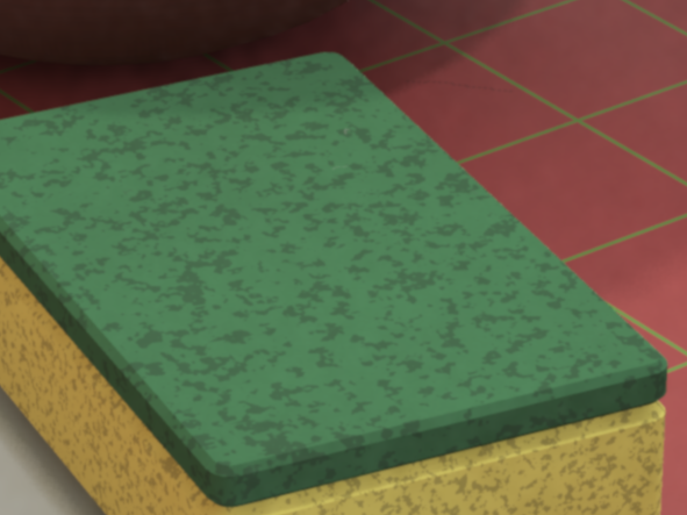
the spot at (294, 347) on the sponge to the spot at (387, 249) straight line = 3cm
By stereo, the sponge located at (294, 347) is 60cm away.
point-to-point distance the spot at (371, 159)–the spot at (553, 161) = 7cm
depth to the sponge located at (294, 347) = 60cm
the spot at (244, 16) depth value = 70cm
